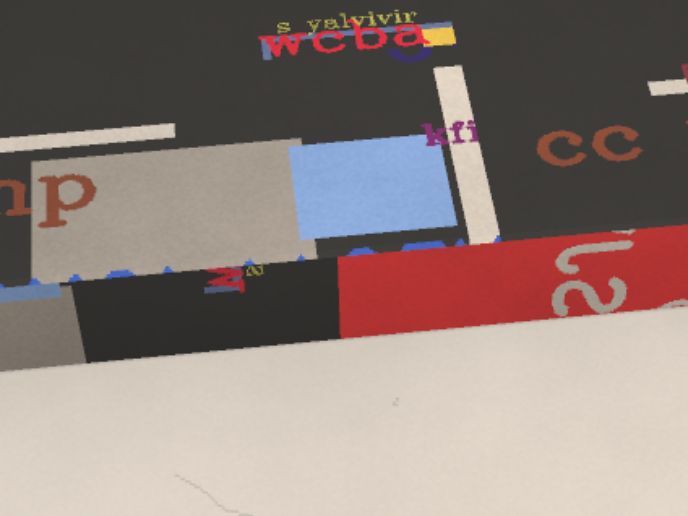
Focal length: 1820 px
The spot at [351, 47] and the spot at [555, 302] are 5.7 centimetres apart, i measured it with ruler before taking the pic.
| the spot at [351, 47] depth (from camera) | 31 centimetres |
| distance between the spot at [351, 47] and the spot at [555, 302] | 5.7 centimetres |
